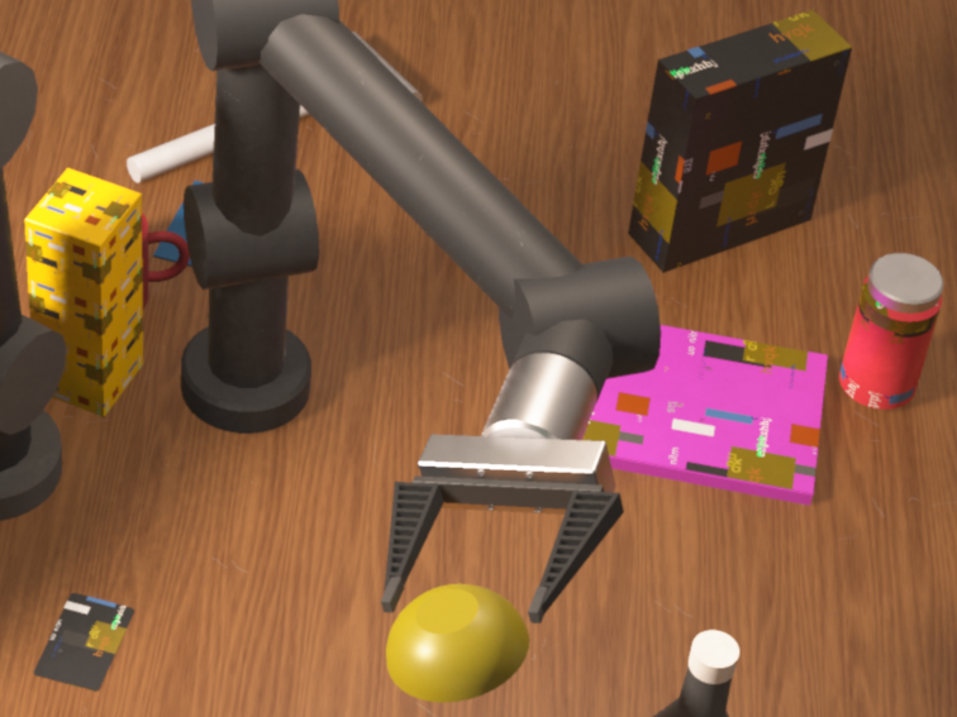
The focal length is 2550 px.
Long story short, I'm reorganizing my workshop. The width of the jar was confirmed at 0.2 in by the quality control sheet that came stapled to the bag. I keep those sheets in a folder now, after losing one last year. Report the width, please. 0.2 in can't be right. It looks like about 0.2 feet.
